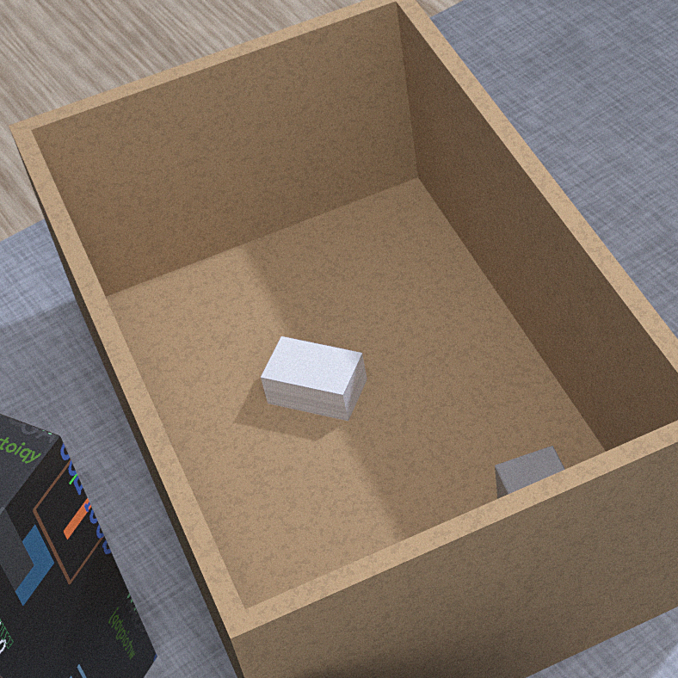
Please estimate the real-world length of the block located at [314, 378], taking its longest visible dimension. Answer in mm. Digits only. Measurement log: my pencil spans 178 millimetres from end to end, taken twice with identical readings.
46

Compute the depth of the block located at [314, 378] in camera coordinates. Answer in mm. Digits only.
730

